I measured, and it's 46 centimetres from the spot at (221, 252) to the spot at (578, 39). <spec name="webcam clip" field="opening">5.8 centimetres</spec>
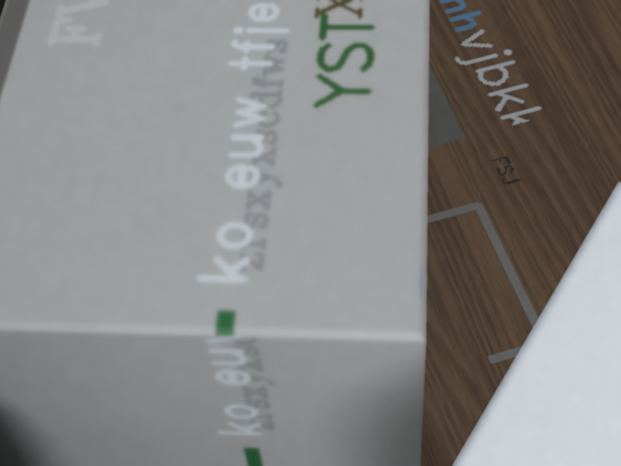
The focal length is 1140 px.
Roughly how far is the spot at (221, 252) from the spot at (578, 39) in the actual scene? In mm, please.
460 mm
